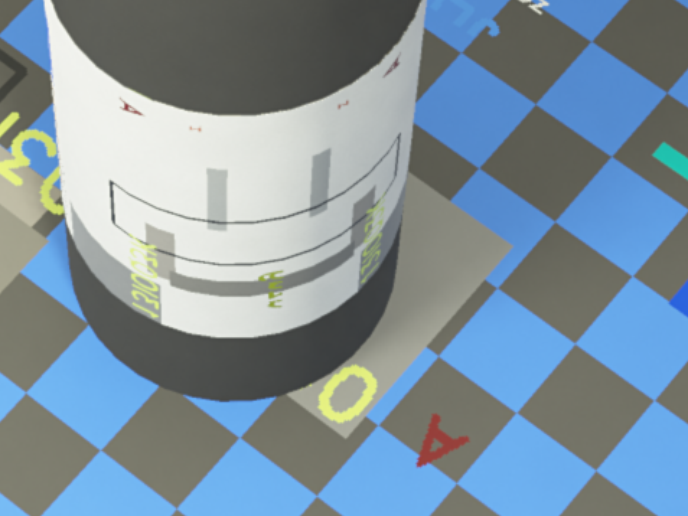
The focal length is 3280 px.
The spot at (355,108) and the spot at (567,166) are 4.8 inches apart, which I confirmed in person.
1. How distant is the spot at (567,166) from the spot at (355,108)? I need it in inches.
4.8 inches, going by the figure you gave.
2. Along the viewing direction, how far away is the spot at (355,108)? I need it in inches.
The camera is 21.1 inches from the spot at (355,108).
